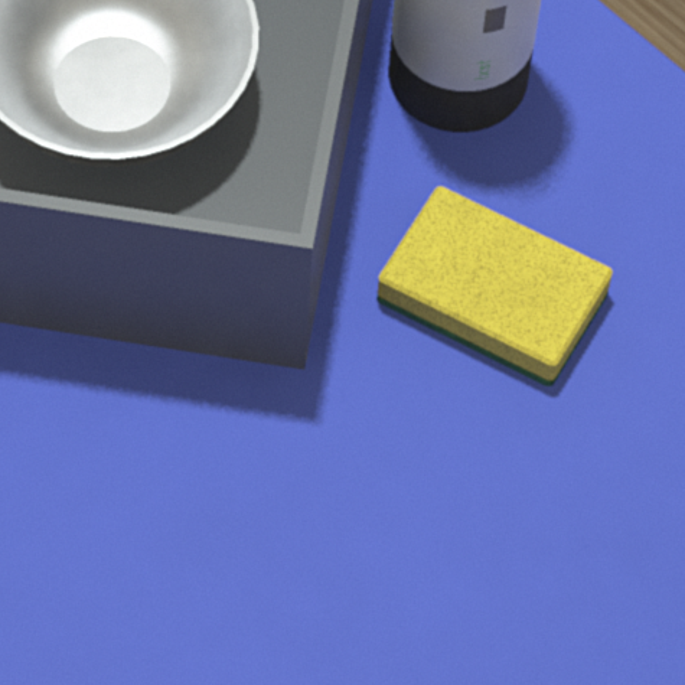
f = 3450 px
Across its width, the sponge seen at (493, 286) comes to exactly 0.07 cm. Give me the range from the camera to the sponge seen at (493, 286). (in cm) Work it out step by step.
0.07 cm can't be right, so I'll go by the picture.
Actual size ≈ 7.0 cm
Endpoints: (463, 345), (522, 226)
Apparent size = √((522 − 463)² + (345 − 226)²) = 133 px
Depth = focal length × actual size / apparent size = 3450 × 7.0 / 133 = 181.6 cm
